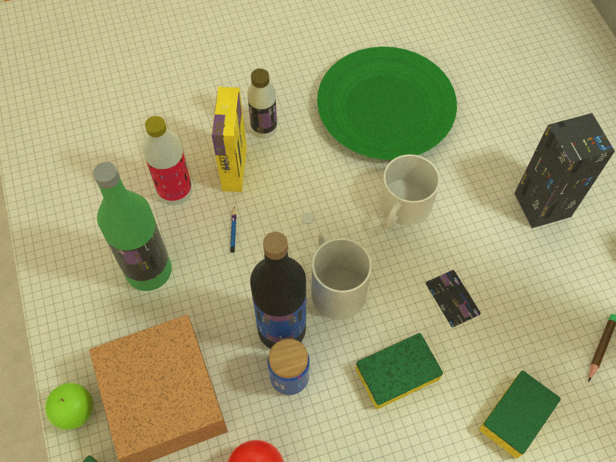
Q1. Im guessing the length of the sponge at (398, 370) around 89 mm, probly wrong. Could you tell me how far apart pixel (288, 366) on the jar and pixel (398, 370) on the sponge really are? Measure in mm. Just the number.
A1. 176

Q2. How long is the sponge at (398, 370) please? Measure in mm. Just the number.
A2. 114

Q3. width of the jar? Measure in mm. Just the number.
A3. 58

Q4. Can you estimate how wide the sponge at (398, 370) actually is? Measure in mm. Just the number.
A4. 75

